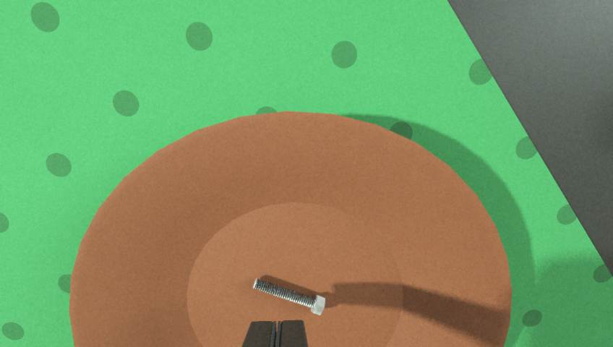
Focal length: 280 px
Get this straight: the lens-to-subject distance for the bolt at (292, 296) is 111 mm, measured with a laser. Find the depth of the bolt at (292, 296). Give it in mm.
The depth of the bolt at (292, 296) is 111 mm.

